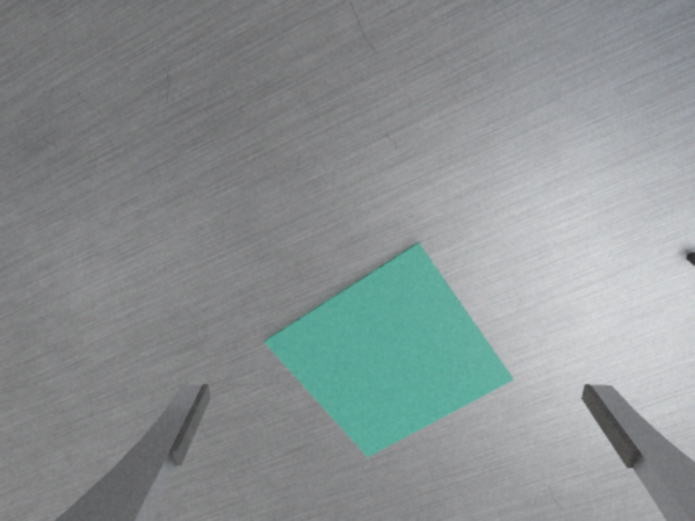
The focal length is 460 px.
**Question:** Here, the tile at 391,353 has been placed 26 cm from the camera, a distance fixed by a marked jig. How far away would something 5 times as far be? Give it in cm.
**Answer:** 130 centimetres

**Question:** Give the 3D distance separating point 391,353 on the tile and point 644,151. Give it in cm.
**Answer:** About 16.2 centimetres

